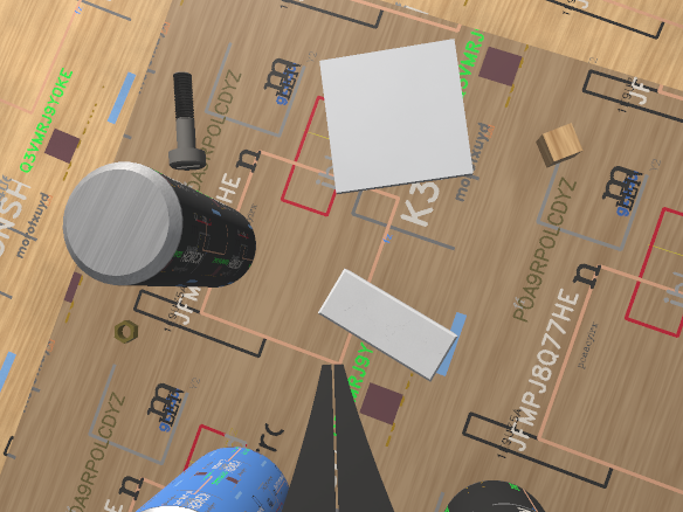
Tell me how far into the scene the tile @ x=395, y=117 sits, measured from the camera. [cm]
Roughly 36 cm.
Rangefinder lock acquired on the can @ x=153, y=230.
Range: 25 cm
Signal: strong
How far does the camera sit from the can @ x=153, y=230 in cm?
Using the given value, 25 cm.
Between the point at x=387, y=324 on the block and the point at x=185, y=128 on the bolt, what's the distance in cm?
18 cm
